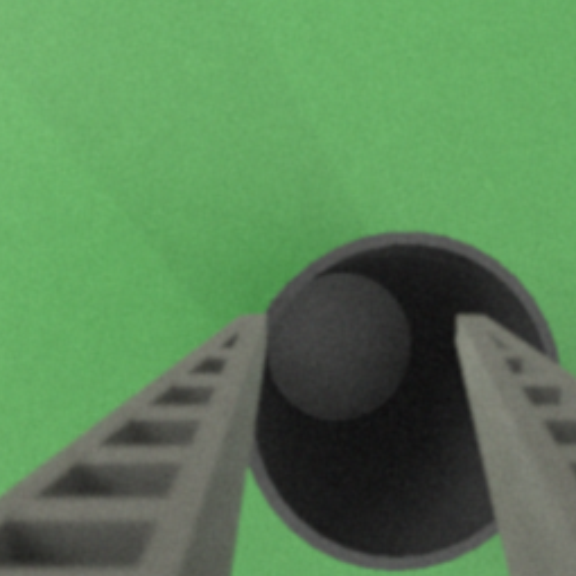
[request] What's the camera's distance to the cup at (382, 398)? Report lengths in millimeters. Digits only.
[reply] 289
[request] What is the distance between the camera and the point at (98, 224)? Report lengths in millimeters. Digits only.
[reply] 278
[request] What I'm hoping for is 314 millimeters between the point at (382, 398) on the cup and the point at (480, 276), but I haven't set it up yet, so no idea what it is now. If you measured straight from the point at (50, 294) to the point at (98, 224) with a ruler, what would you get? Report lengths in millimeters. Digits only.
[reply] 26
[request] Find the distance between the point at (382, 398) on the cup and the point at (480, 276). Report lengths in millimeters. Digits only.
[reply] 90
